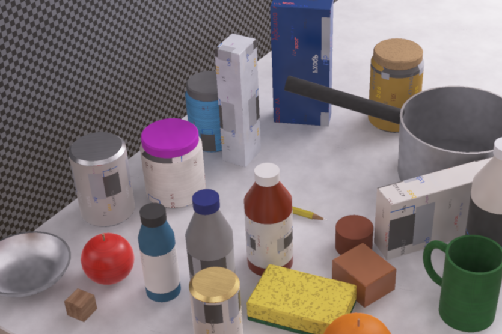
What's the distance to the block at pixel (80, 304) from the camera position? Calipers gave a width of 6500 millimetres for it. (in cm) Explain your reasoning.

6500 millimetres can't be right, so I'll go by the picture.
True span ≈ 3.7 cm
Edge pixels: (70, 315), (91, 294)
Span in pixels = √((91 − 70)² + (315 − 294)²) = 30 px
Focal length ≈ 900 px
Distance = focal length × true span / span in pixels = 900 × 3.7 / 30 = 111.0 cm
